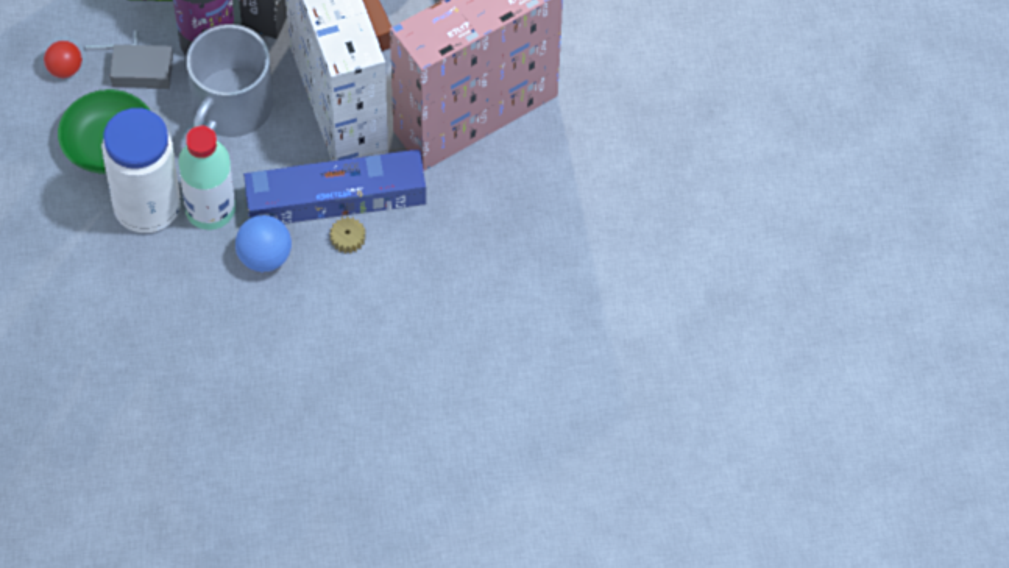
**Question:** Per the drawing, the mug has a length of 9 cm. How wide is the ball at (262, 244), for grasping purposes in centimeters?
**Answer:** Width-wise, the ball at (262, 244) comes in at 4 cm.

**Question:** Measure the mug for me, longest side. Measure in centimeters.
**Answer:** The true length of the mug, not its pixel size, is 9 cm.

